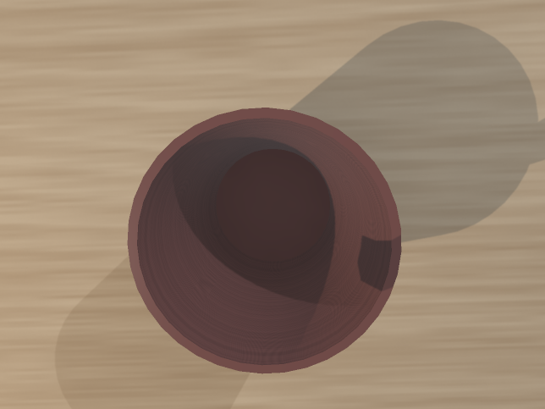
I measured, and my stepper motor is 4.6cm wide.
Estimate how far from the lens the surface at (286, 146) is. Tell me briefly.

Estimated at 19.3cm.

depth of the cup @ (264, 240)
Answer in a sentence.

The camera is 21.4cm from the cup @ (264, 240).

